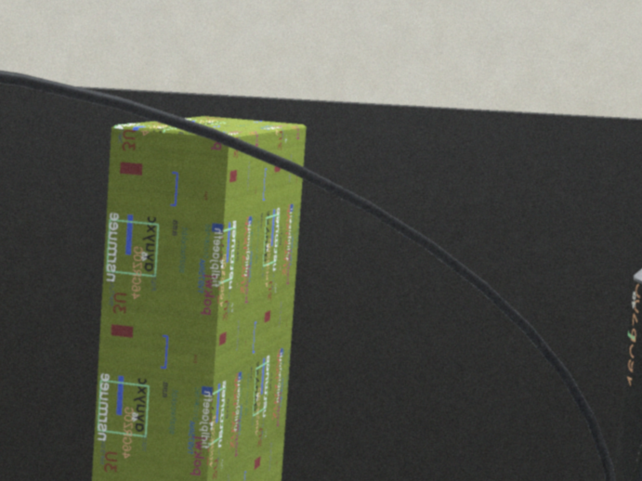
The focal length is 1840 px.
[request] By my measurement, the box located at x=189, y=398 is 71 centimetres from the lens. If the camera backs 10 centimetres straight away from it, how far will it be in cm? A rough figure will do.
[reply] 81
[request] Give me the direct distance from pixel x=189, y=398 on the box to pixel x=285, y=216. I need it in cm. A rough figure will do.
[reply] 11
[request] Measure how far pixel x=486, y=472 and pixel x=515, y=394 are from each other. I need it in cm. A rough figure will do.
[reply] 7
